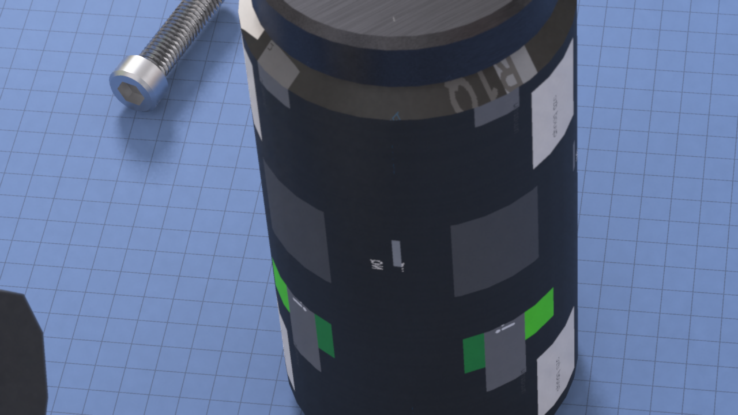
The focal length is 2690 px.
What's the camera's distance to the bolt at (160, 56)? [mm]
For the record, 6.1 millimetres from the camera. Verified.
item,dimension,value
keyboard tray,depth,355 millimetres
6.1 millimetres can't be right. It looks like about 757 millimetres.
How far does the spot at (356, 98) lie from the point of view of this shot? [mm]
570 millimetres
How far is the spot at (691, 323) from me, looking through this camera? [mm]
696 millimetres
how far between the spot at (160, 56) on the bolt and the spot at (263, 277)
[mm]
80 millimetres
